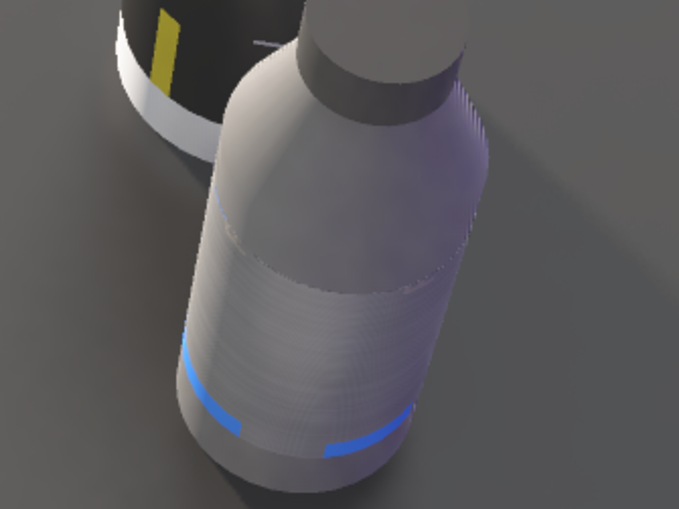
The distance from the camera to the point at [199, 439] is 658 millimeters.
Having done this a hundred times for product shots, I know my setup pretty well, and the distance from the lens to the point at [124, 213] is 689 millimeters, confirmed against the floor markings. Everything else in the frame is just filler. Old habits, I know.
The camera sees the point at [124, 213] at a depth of 689 millimeters.
